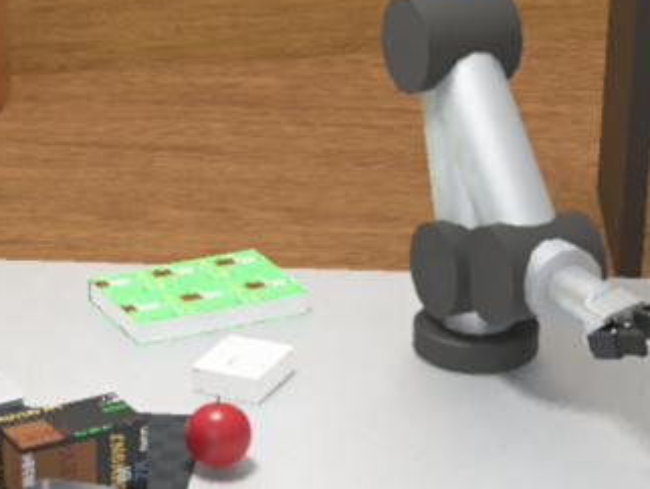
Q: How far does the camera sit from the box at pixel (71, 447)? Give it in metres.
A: The distance between the lens and the box at pixel (71, 447) is 1.96 meters.
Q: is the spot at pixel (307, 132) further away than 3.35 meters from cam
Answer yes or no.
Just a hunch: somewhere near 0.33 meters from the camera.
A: Yes
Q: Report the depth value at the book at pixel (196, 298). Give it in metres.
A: Seen from the camera, the book at pixel (196, 298) lies at a depth of 2.39 meters.
